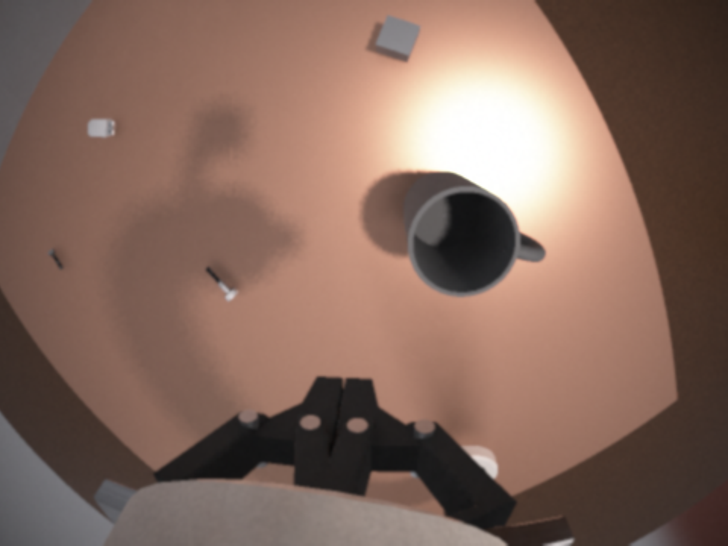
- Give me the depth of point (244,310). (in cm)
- ~34 centimeters
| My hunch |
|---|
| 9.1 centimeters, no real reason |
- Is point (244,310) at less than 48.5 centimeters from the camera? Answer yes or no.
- yes
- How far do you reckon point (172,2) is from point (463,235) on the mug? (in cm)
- ~35.3 centimeters
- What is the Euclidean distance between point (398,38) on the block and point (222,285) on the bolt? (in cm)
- ~26.3 centimeters
